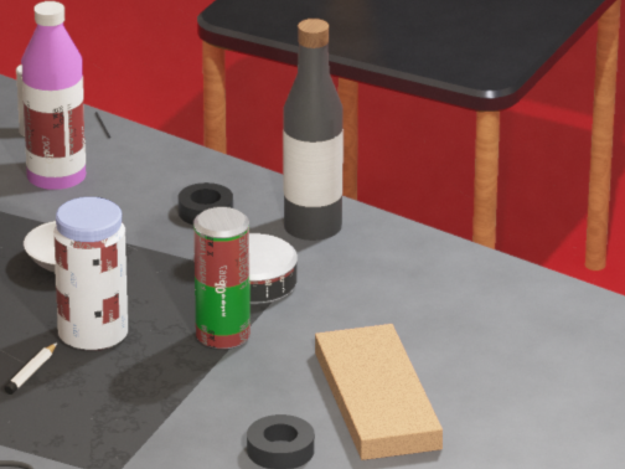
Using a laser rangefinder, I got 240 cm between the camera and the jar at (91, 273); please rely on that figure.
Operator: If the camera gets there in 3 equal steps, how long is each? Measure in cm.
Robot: 80
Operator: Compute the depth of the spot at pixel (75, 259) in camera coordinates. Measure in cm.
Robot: 240
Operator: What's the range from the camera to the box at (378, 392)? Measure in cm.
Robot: 236
